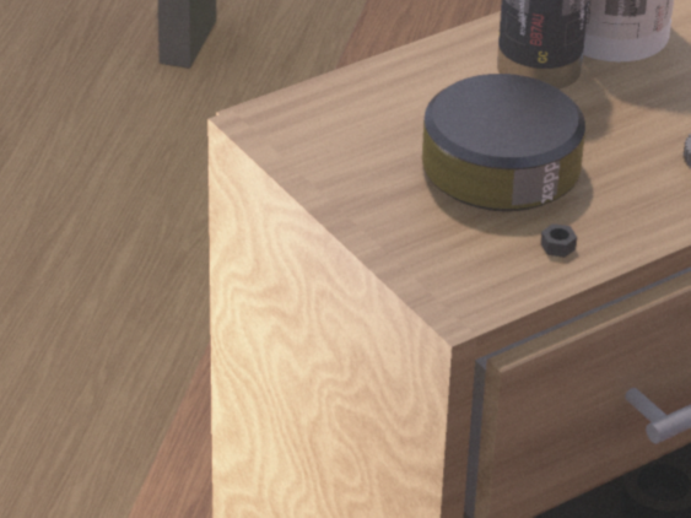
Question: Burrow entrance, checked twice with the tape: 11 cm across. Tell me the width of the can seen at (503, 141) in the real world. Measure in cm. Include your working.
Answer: Distance from the camera: about 126.8 cm
Opposite edges: (422, 142), (583, 142)
Apparent size = 583 - 422 = 161 px
Focal length: about 2430 px
True size = distance from the camera * apparent size / focal length = 126.8 * 161 / 2430 = 8.4 cm
